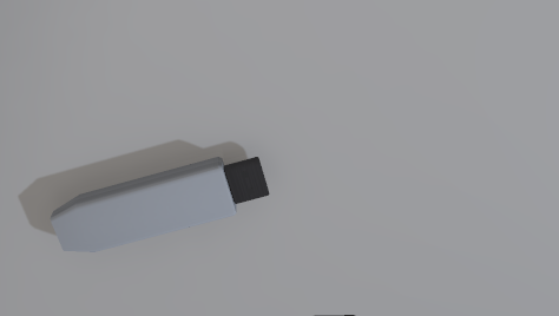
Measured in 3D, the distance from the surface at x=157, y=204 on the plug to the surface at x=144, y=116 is 0.017 metres.
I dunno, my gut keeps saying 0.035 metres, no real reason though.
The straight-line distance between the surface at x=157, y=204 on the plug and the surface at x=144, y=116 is 0.017 metres.
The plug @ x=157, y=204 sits 0.131 metres from the camera.
